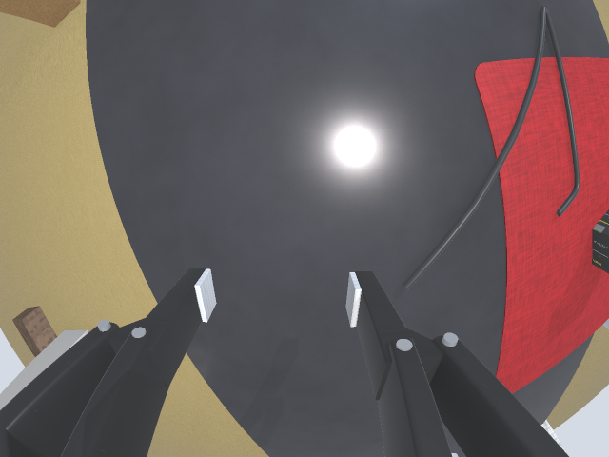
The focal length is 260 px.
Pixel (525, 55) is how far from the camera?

11.3 centimetres.

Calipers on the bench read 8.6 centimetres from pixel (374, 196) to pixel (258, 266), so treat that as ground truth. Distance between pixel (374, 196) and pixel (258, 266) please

You said it's 8.6 centimetres.

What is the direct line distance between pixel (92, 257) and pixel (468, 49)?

It comes to 152 centimetres.

